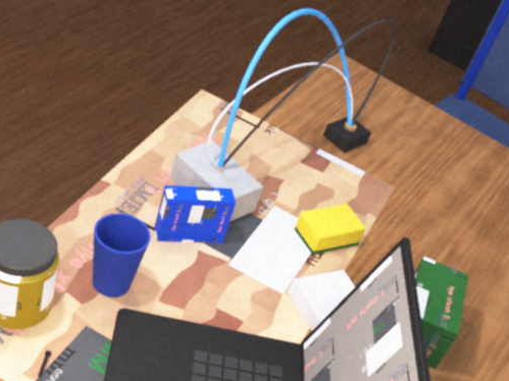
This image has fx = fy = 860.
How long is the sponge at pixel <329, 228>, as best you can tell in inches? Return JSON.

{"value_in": 3.7}

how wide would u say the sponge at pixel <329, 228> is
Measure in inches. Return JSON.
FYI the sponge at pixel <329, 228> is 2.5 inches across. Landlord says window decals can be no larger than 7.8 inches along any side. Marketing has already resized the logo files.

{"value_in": 2.5}

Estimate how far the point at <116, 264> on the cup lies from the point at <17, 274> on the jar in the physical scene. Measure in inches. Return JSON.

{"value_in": 5.2}

